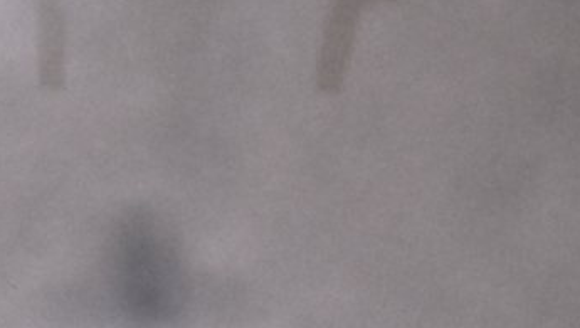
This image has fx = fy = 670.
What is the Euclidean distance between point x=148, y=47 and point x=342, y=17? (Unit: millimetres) 91mm
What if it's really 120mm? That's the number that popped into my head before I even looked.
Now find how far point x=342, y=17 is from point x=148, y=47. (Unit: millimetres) 91mm
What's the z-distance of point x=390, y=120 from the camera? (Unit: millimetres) 334mm
